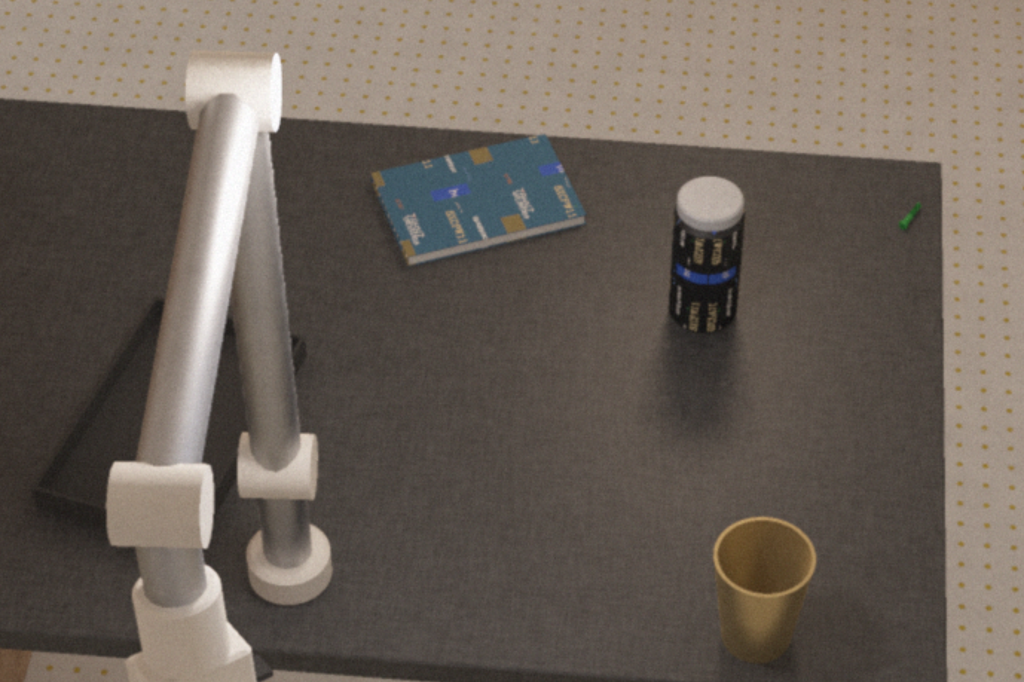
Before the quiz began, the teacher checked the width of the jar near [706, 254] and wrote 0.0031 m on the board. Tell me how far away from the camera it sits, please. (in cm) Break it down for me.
0.0031 m can't be right, so I'll go by the picture.
True size ≈ 6.3 cm
Edges: (672, 252), (741, 256)
Size in the image = √((741 − 672)² + (256 − 252)²) = 69 px
Focal length ≈ 2540 px
Distance from the camera = focal length × true size ÷ size in the image = 2540 × 6.3 ÷ 69 = 231.9 cm
